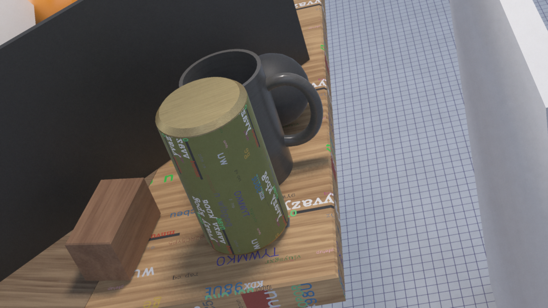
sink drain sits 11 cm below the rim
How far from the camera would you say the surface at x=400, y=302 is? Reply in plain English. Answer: 134.8 cm, roughly.
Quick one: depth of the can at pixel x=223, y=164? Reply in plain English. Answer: The camera is 54.4 cm from the can at pixel x=223, y=164.
